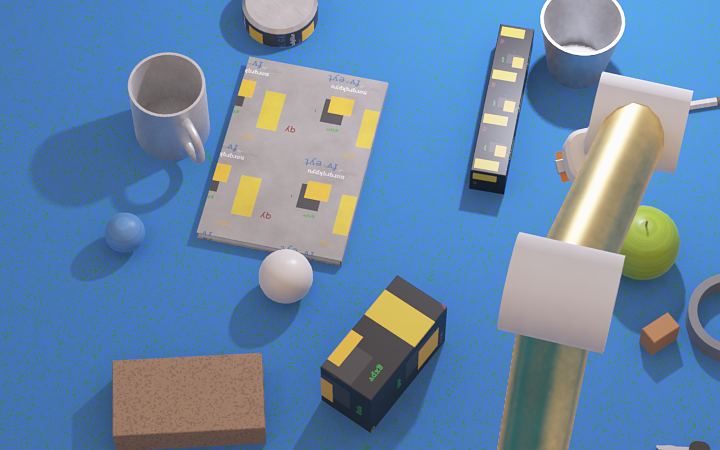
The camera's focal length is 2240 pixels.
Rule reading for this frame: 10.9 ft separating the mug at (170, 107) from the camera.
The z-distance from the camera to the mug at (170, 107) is 10.9 ft.
